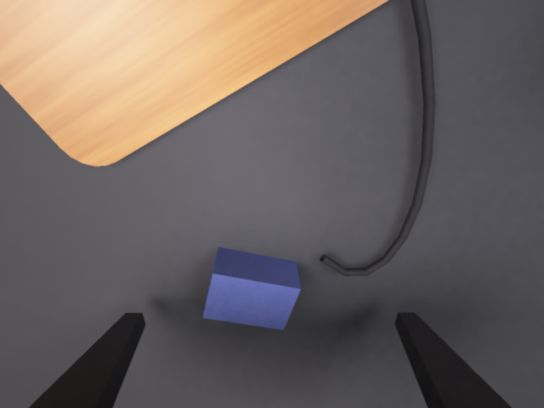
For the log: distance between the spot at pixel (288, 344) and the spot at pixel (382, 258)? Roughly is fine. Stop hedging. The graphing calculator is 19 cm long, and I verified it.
Straight line: 7 cm.
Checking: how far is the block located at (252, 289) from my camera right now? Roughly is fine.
Close to 11 cm.
